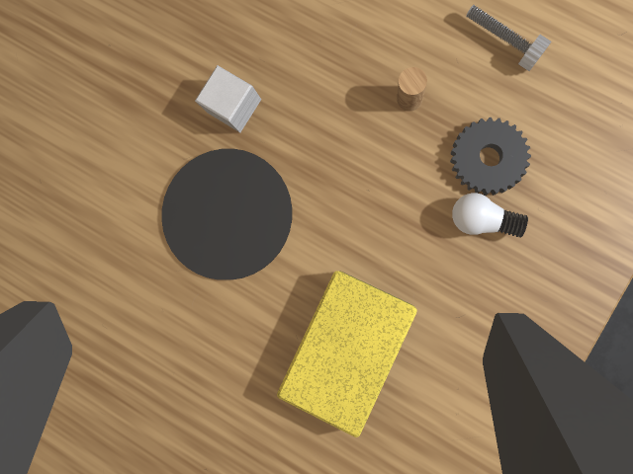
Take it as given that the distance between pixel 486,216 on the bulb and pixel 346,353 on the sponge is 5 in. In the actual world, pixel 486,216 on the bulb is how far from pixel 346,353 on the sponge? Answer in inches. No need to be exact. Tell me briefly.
Straight line: 5 in.
